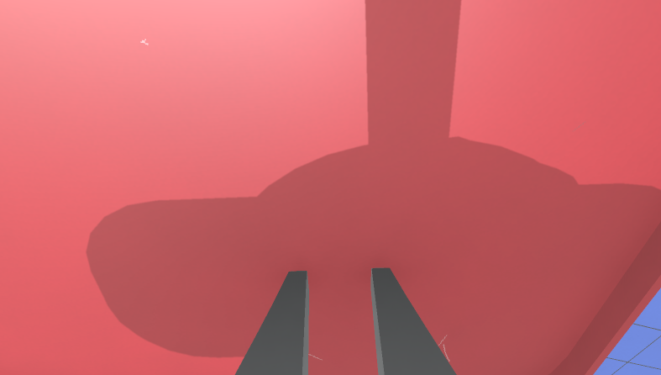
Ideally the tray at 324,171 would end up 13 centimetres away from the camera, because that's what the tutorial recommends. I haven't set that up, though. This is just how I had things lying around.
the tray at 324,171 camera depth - 10.3 centimetres
